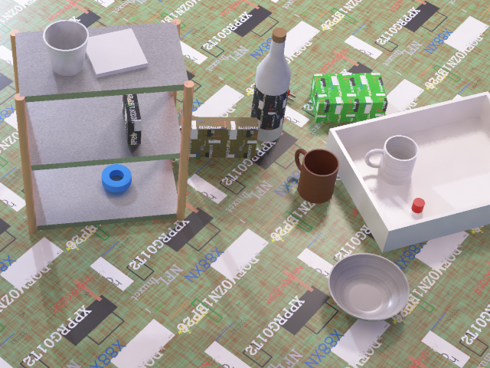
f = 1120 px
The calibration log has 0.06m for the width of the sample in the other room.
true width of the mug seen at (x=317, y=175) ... 0.08m.
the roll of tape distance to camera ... 2.42m.
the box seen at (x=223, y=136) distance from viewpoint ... 2.47m.
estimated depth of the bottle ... 2.43m.
